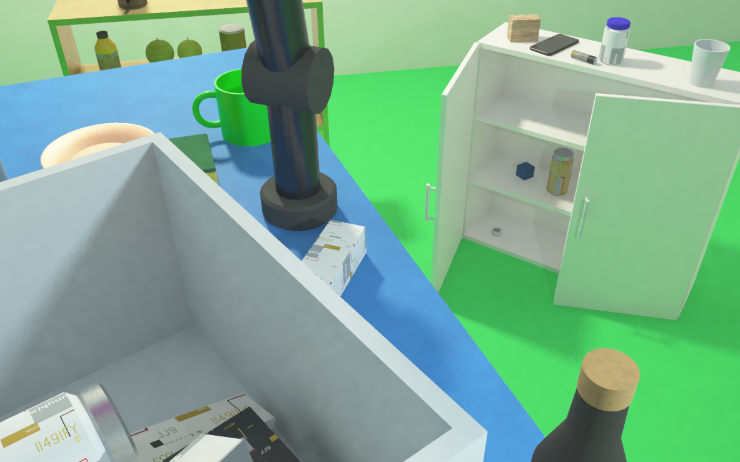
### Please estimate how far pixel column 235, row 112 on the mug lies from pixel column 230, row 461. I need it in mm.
664 mm

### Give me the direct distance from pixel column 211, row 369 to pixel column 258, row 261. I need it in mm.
225 mm

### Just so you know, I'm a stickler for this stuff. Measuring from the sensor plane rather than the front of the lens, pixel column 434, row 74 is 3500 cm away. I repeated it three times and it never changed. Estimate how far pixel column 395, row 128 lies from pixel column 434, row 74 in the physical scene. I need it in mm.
599 mm

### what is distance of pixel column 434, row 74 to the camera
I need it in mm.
That 3500 cm doesn't fit this picture. I'd estimate 3483 mm.

